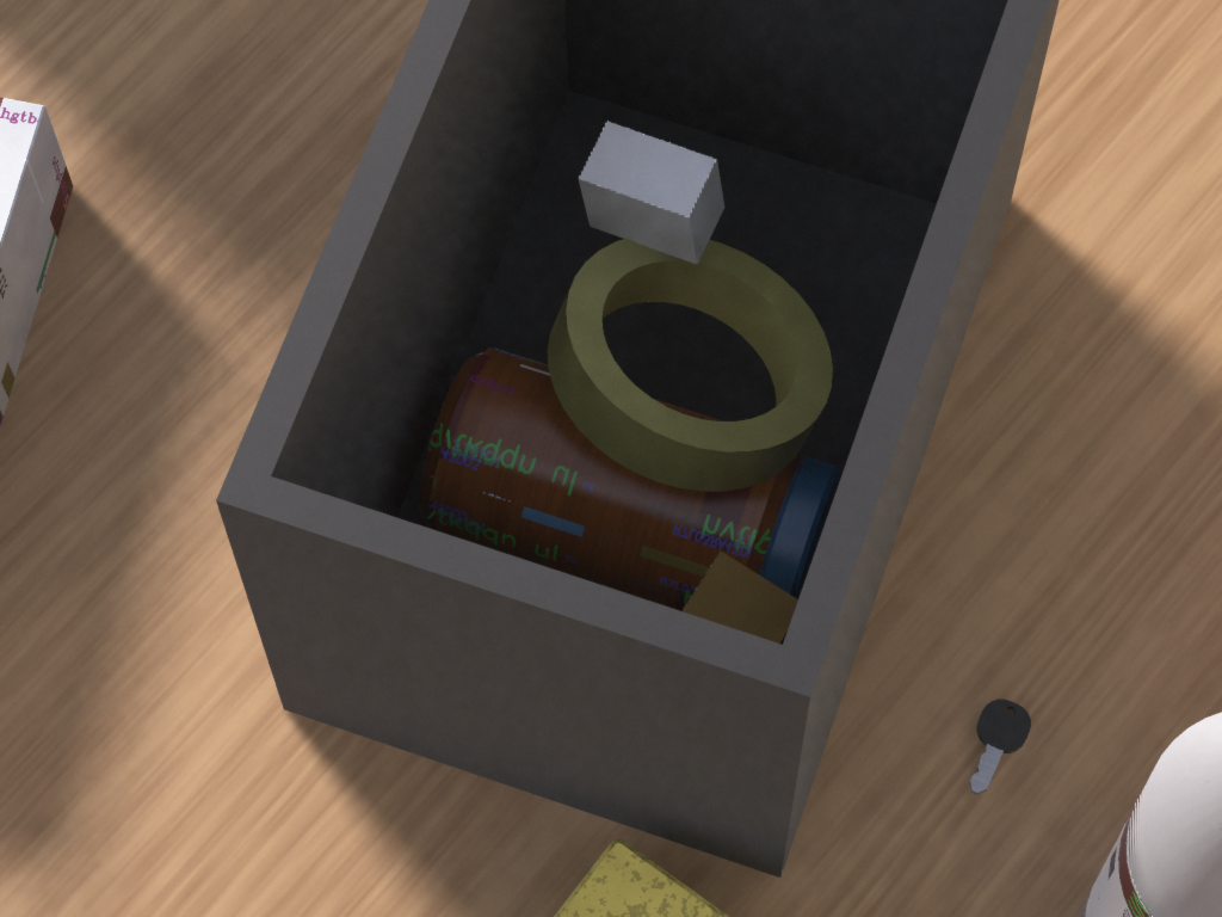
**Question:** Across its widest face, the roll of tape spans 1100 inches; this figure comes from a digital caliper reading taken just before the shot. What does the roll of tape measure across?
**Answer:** I think there's been a mix-up: it looks like 4 inches, not 1100 inches.

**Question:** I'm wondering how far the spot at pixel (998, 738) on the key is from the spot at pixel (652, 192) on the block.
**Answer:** approx 9.8 inches

